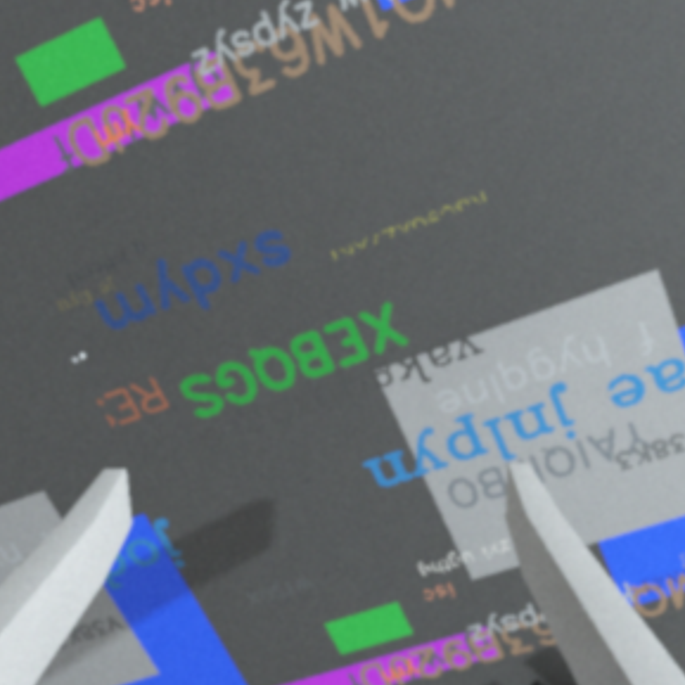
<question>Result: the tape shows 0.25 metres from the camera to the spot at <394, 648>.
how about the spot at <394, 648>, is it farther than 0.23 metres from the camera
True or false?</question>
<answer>True.</answer>
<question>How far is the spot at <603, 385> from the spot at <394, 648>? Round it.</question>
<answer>0.11 metres</answer>
